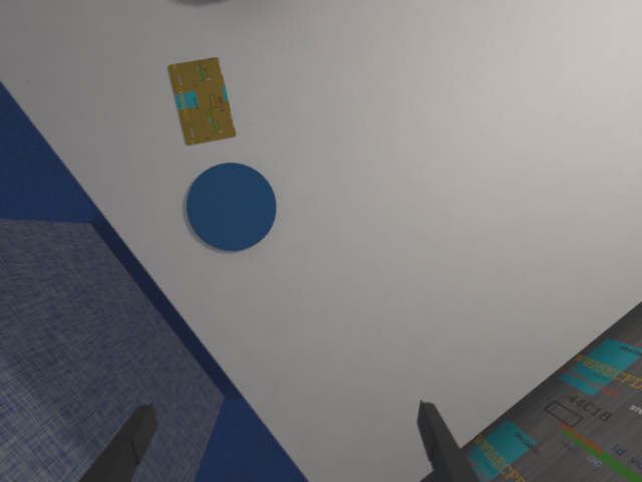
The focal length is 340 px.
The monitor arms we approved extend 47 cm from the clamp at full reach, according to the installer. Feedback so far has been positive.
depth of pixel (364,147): 39 cm
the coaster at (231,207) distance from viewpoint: 37 cm
